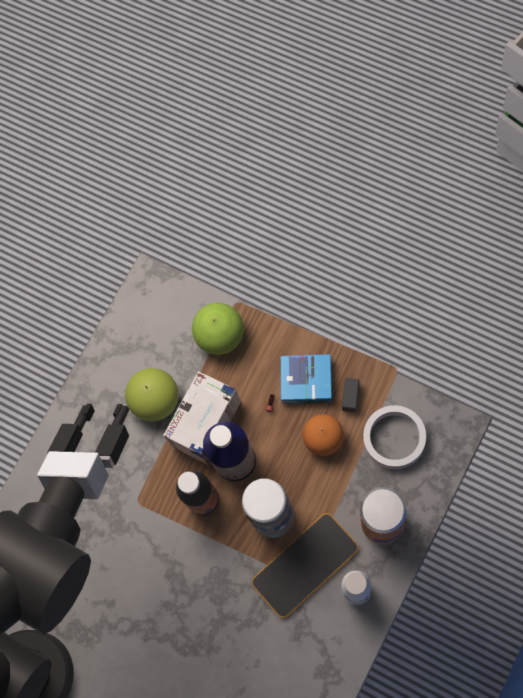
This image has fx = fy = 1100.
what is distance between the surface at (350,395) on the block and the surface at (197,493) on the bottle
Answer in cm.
29.4cm
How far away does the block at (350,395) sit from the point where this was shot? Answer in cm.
172cm
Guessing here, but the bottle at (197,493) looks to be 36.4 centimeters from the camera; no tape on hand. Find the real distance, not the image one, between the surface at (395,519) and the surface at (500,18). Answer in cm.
180.6cm
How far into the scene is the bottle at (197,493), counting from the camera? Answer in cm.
160.1cm
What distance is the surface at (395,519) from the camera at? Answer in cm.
156cm
